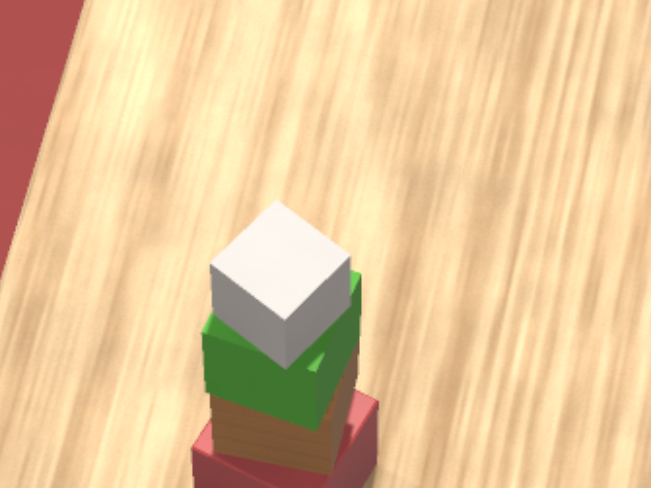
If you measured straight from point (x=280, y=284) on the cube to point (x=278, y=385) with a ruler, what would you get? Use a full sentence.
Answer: Between point (x=280, y=284) on the cube and point (x=278, y=385), the distance is 5.3cm.
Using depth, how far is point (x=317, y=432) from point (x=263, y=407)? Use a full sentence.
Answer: A straight line from point (x=317, y=432) to point (x=263, y=407) would be 2.5cm long.
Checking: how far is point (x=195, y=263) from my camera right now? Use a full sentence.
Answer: Relative to the camera, point (x=195, y=263) sits at a depth of 139.3cm.
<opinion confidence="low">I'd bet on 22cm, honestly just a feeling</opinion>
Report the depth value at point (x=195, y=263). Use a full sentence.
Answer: The camera sees point (x=195, y=263) at a depth of 139.3cm.
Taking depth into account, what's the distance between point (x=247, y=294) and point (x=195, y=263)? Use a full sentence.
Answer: Taking depth into account, point (x=247, y=294) and point (x=195, y=263) are 20.4cm apart.
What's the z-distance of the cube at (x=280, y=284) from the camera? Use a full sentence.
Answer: In camera coordinates, the cube at (x=280, y=284) has a depth of 119cm.
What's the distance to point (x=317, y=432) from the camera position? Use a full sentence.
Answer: The camera sees point (x=317, y=432) at a depth of 126cm.
